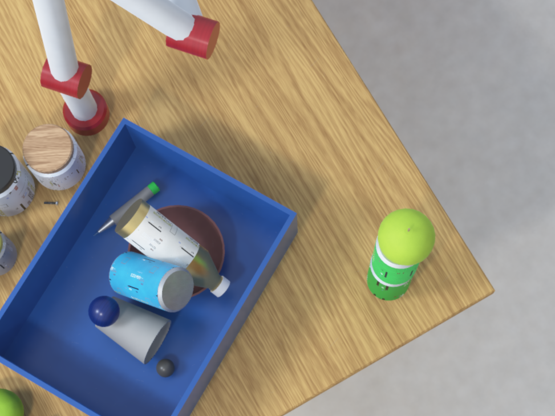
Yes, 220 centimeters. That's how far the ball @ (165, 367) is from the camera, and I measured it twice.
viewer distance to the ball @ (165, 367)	220 centimeters.
